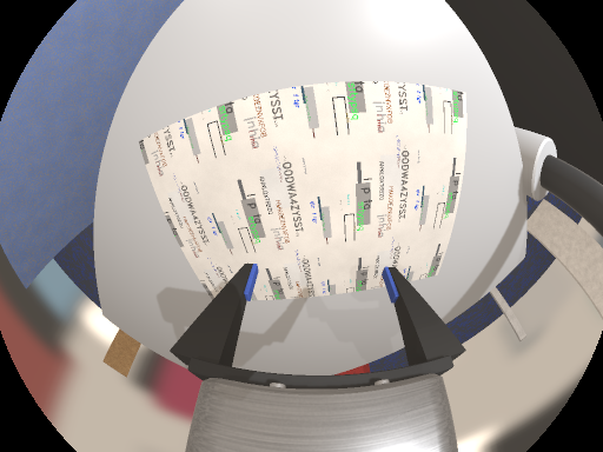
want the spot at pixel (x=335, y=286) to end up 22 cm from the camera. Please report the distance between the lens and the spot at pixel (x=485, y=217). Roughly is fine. 16 cm.
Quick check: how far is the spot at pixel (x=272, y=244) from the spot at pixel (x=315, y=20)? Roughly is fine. 19 cm.
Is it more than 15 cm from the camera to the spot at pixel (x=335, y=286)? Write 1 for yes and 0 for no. 1
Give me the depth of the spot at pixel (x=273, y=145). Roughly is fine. 14 cm.
